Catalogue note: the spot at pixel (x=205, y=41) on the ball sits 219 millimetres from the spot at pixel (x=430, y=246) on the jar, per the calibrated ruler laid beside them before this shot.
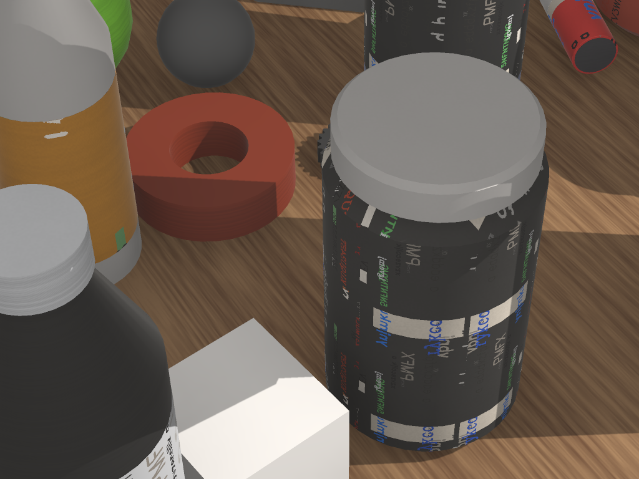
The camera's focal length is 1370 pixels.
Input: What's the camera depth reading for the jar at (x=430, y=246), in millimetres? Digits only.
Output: 390
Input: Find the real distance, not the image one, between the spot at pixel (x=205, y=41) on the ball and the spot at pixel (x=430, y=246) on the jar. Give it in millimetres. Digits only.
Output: 219
